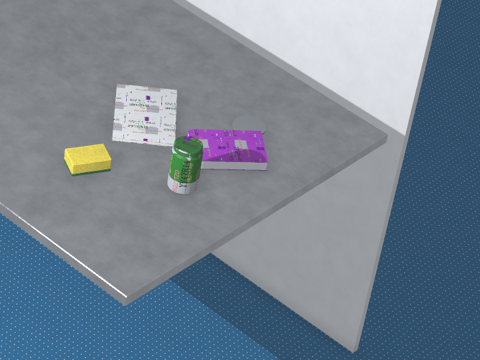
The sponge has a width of 7 cm.
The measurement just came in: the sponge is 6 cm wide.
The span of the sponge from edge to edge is 6 cm.
